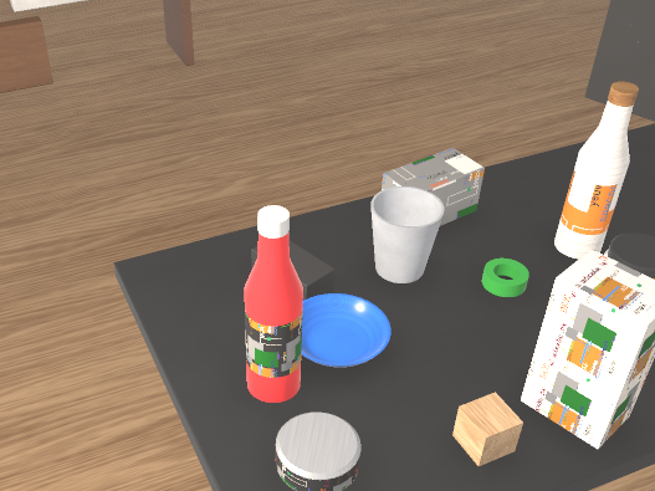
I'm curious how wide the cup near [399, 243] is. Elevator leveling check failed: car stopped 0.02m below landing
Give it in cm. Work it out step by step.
Distance ≈ 101.3 cm
Opposite edges: (373, 224), (433, 244)
Span in the image = √((433 - 373)² + (244 - 224)²) = 63 px
Focal length ≈ 830 px
Physical span = distance · span in the image / focal length = 101.3 · 63 / 830 = 7.7 cm
